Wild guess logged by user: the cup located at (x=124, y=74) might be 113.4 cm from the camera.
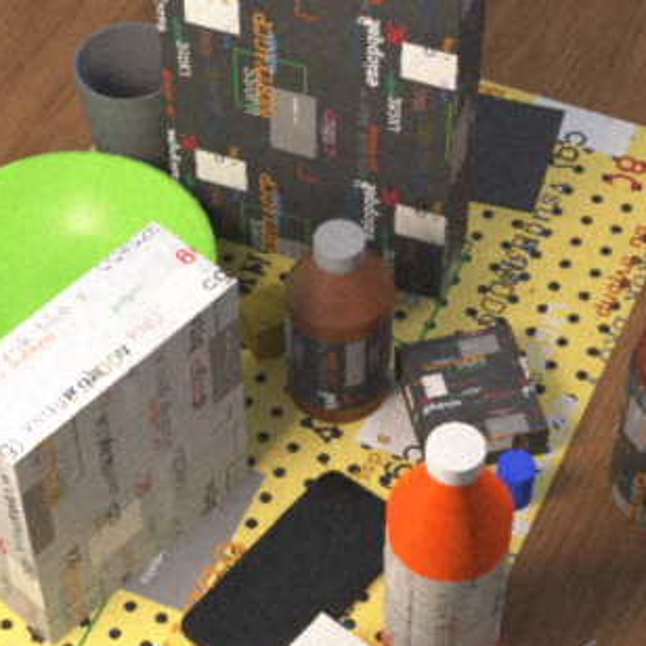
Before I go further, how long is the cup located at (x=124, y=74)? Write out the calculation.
Depth ≈ 136.7 cm
Edge pixels: (113, 23), (125, 155)
Size in pixels = √((125 − 113)² + (155 − 23)²) = 133 px
Focal length ≈ 2080 px
Physical size = depth × size in pixels ÷ focal length = 136.7 × 133 ÷ 2080 = 8.7 cm
